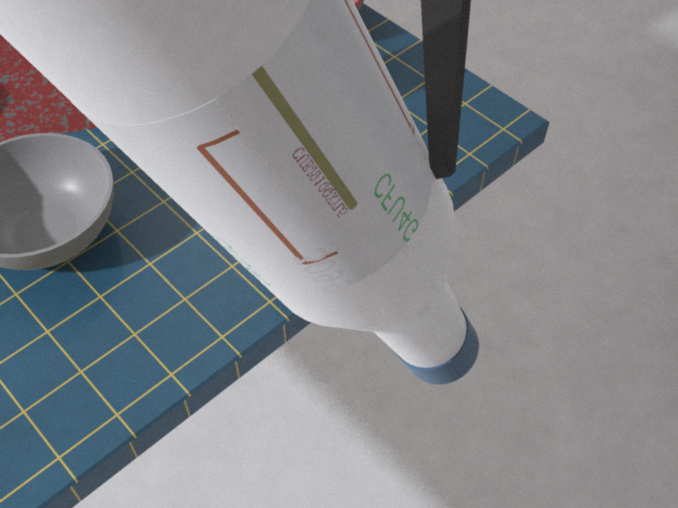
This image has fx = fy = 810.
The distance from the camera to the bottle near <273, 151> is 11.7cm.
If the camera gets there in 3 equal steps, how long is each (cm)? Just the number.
3.9
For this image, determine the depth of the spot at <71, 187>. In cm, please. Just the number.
48.3
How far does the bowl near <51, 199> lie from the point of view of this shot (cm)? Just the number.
48.3
